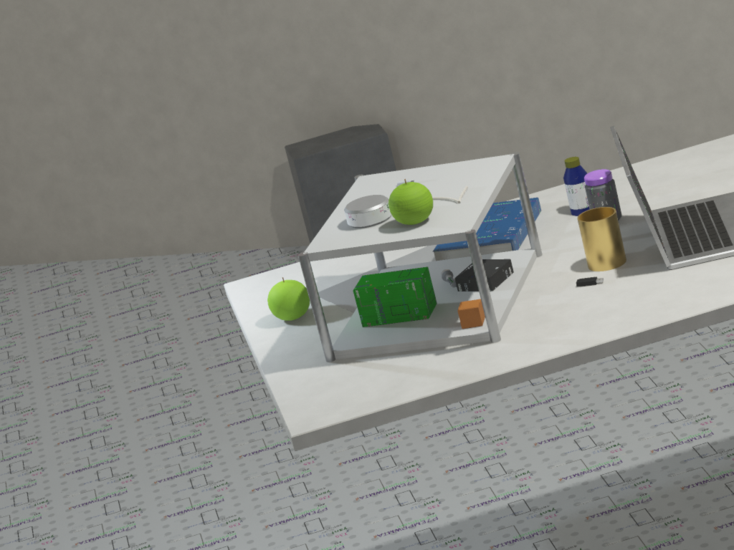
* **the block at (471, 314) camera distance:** 14 feet
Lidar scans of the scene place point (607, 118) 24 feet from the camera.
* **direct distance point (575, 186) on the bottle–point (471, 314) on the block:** 2 feet
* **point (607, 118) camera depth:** 24 feet
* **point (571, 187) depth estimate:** 16 feet
